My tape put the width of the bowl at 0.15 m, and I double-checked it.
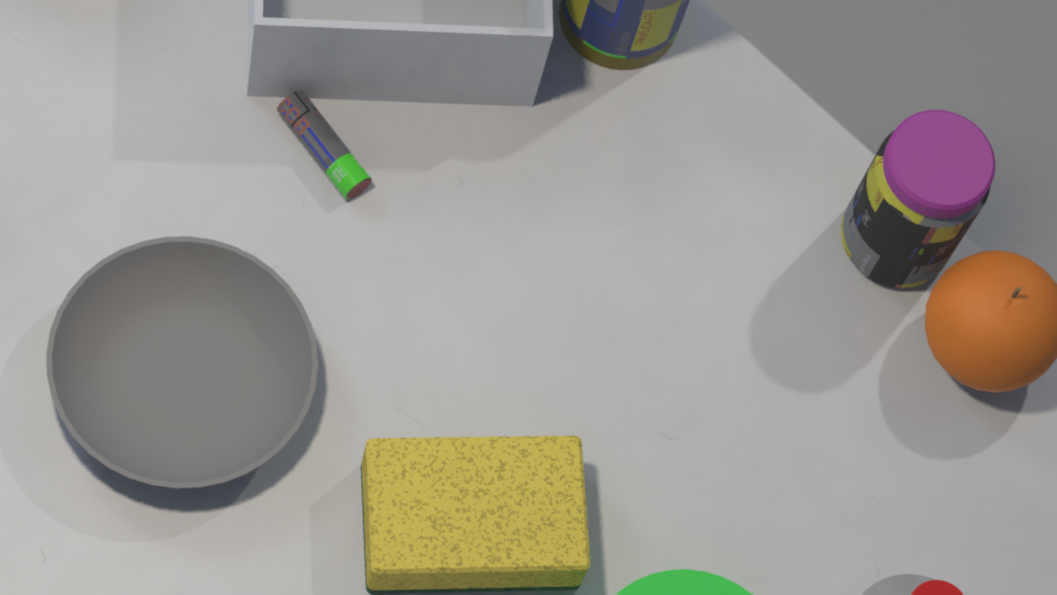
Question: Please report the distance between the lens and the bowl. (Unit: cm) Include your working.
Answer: Physical size = 15.0 cm (your figure)
Opposite edges: (47, 362), (317, 362)
Apparent size = 317 − 47 = 270 px
Focal length ≈ 3110 px
Distance from the camera = focal length × physical size ÷ apparent size = 3110 × 15.0 ÷ 270 = 172.8 cm
